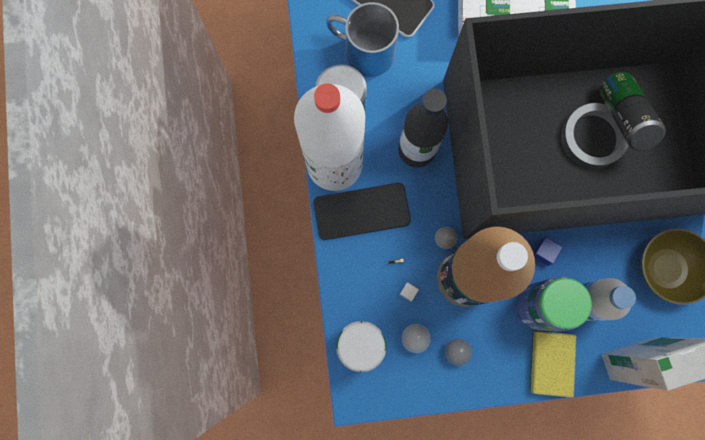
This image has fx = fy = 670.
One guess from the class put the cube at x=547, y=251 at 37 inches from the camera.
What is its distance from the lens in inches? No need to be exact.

40

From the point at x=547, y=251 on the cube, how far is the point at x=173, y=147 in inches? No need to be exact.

27

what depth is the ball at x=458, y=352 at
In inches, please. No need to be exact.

38

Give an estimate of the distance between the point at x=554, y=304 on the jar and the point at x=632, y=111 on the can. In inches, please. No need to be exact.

12

